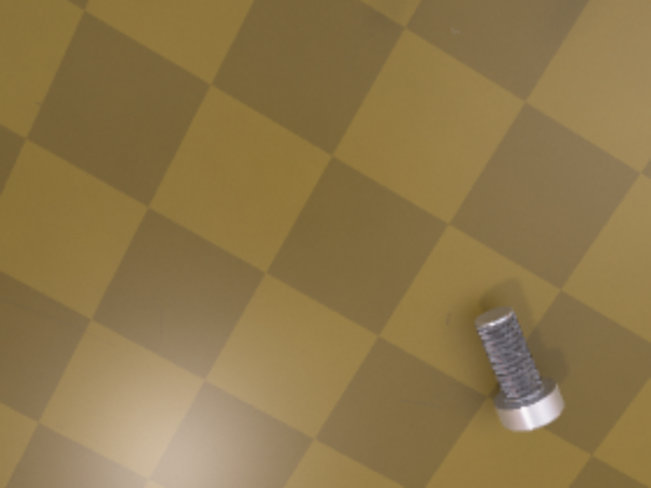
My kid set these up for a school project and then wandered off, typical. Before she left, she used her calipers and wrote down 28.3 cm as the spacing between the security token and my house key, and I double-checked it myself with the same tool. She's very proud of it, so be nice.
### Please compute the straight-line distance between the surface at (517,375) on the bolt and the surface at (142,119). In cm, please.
16.9

